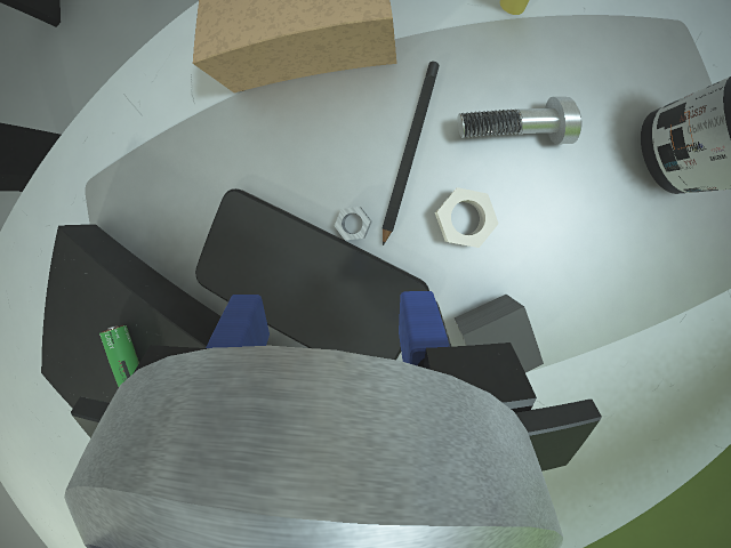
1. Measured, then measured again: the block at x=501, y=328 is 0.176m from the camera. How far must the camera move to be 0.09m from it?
0.086m
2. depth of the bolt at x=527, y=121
~0.173m
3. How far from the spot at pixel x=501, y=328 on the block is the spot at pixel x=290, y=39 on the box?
~0.195m
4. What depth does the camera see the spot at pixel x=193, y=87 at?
~0.218m
